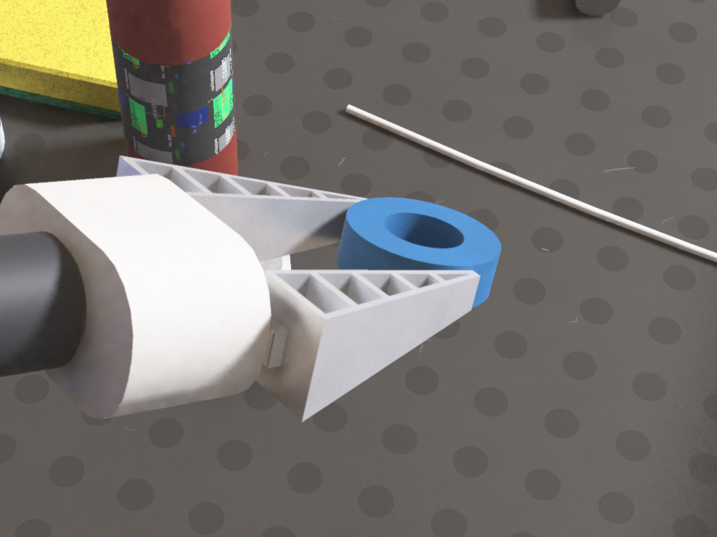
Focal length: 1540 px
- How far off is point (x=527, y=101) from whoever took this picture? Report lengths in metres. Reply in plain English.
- I'd estimate 0.891 m.
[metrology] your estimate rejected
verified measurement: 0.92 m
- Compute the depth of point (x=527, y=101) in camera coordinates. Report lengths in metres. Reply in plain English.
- 0.92 m from the camera.
